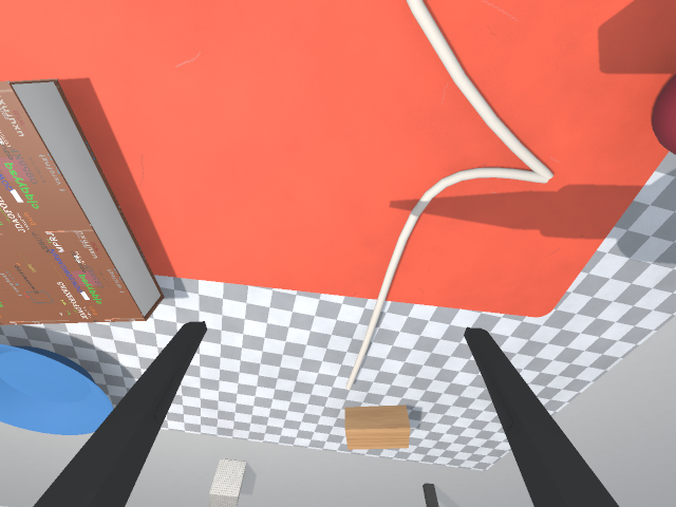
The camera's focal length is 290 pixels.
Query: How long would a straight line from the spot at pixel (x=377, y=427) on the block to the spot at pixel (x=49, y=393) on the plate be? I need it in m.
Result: 0.368 meters
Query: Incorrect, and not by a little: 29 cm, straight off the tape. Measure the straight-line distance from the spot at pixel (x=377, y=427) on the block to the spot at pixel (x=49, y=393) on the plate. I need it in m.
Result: 0.29 meters
